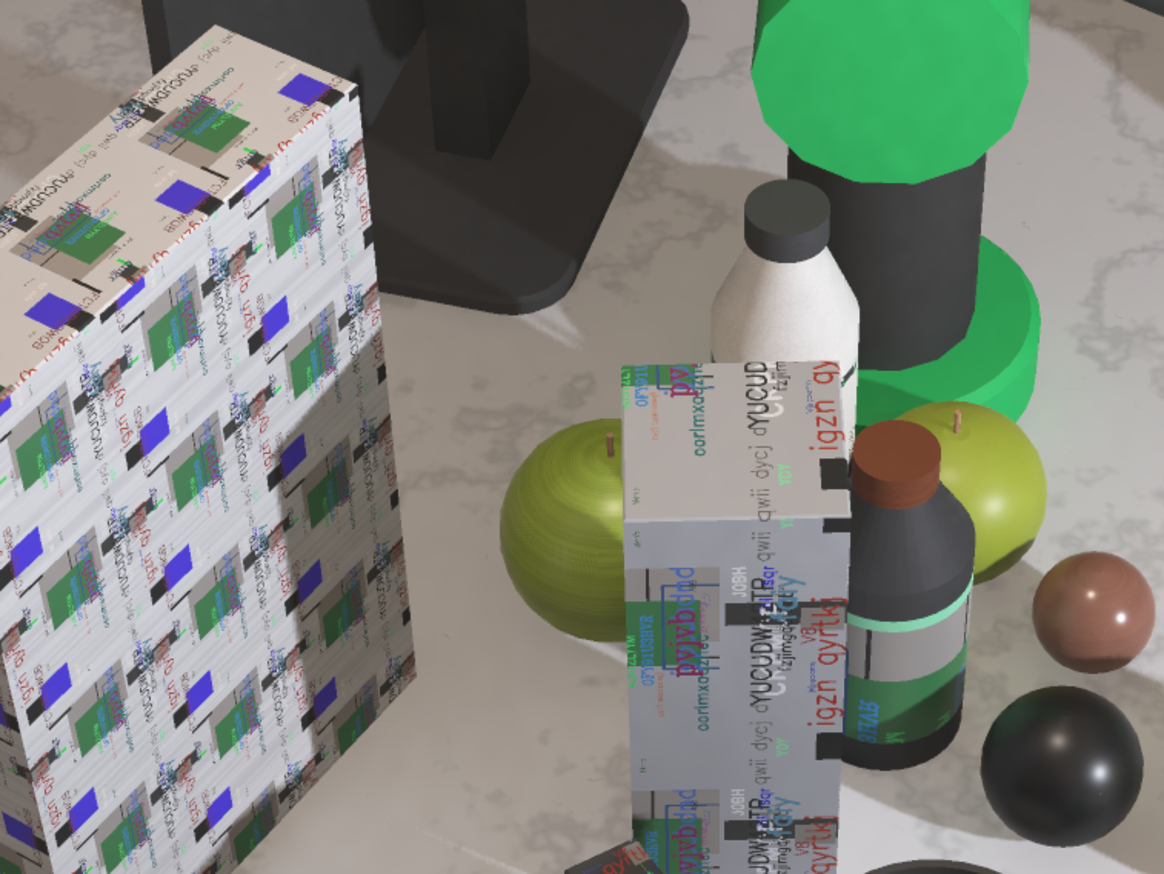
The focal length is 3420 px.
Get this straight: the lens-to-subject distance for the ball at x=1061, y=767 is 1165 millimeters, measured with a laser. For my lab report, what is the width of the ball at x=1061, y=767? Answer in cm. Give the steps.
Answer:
Distance from the camera = 116.5 cm (as stated)
Edges: (981, 767), (1143, 767)
Size in pixels = 1143 - 981 = 162 px
True size = distance from the camera × size in pixels / focal length = 116.5 × 162 / 3420 = 5.5 cm
